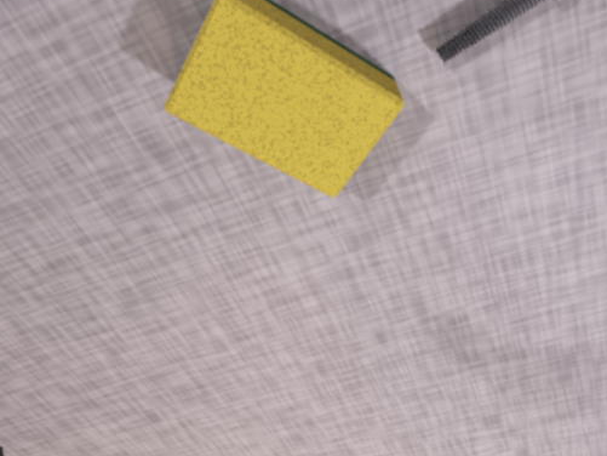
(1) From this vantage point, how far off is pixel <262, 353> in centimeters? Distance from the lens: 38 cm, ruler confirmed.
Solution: 38 cm.
